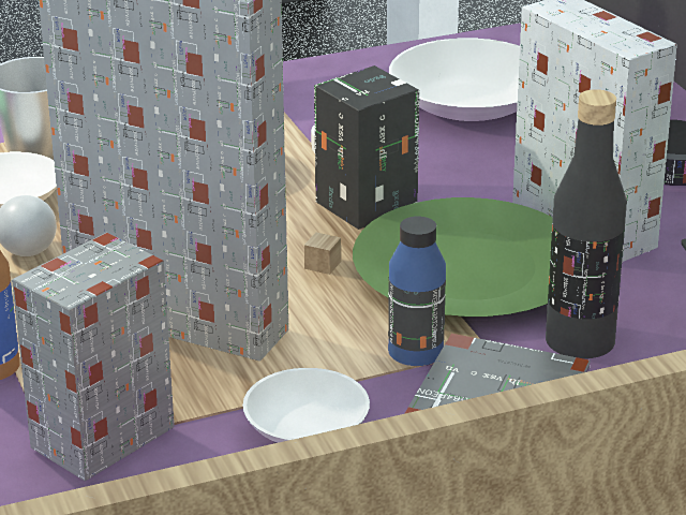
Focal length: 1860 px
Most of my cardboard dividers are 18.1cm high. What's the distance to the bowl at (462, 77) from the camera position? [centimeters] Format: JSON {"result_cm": 204.4}
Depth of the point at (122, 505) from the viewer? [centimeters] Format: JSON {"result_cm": 101.9}
